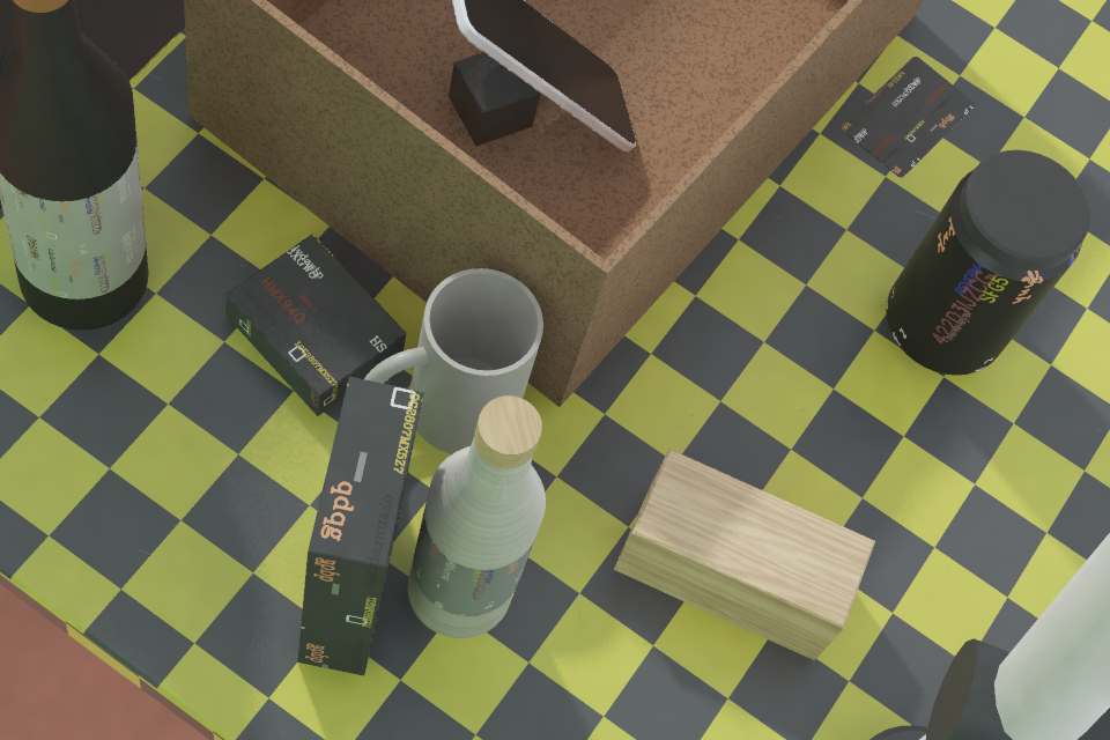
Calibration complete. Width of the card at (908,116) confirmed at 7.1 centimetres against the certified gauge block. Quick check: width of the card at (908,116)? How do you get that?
Real size ≈ 7.1 cm (from the question)
Answer: 7.1 cm
